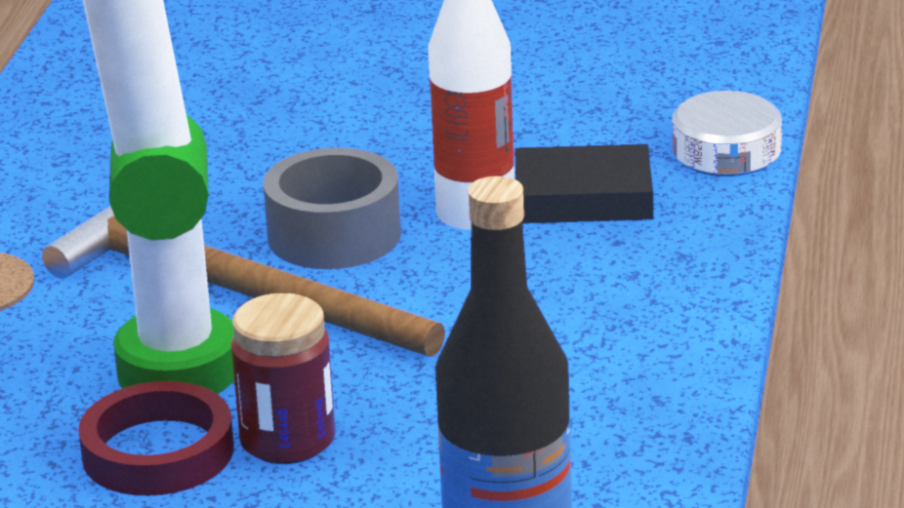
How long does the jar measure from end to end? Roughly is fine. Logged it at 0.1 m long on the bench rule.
0.1 m

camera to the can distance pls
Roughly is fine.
approximately 2 m

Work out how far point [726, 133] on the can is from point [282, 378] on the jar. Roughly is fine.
approximately 0.4 m

